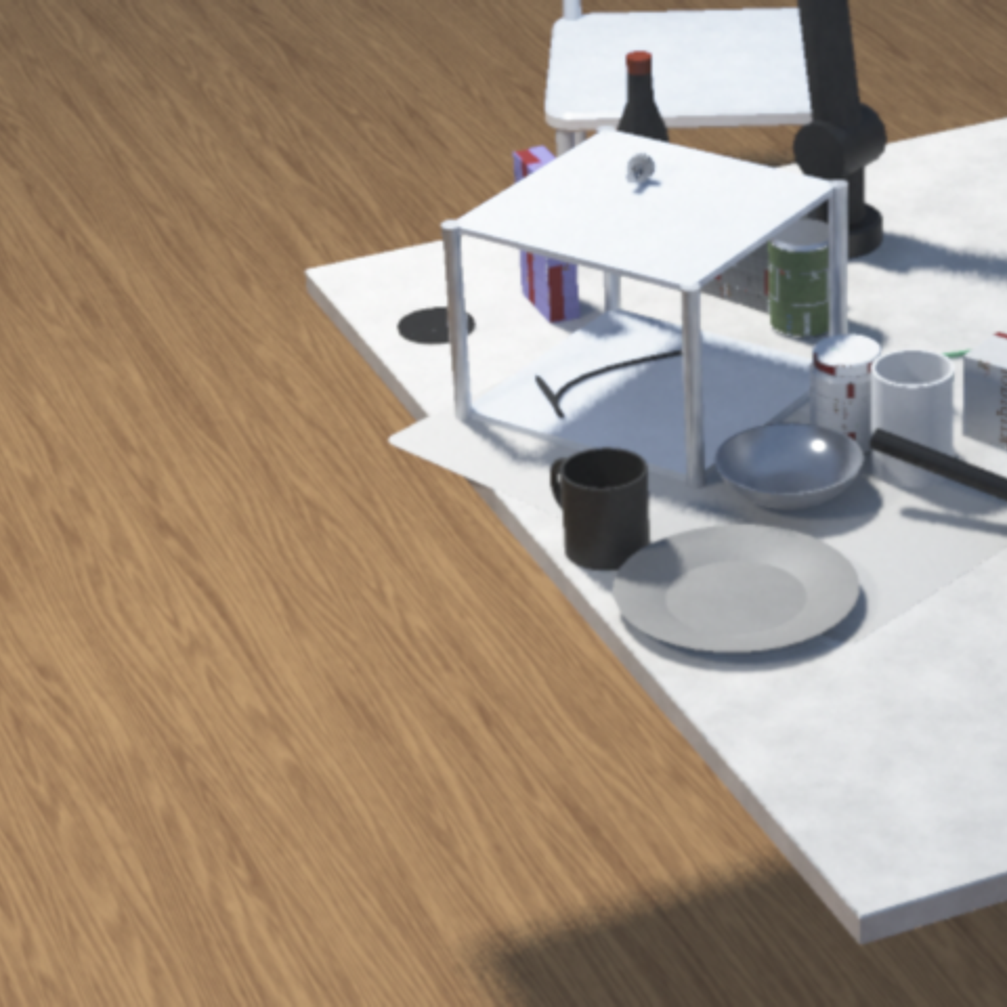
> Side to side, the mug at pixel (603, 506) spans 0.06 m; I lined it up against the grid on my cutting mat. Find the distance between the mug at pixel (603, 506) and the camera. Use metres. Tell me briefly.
Depth: 2.32 m.
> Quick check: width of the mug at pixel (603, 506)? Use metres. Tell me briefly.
0.06 m
